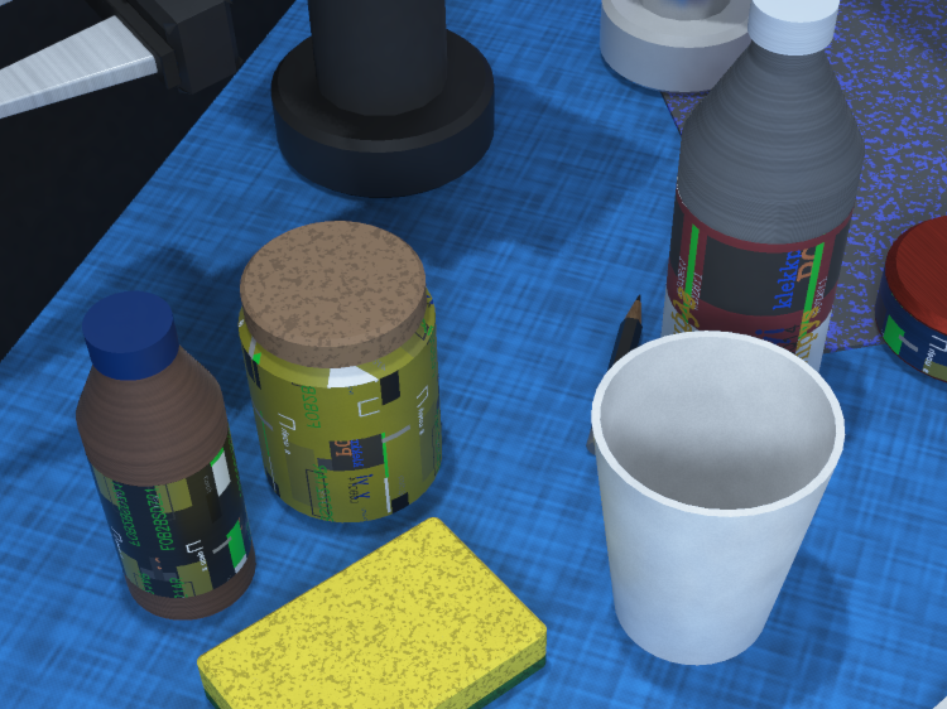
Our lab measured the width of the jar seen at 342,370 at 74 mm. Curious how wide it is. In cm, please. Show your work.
Real size ≈ 7.4 cm (from the question)
Answer: 7.4 cm
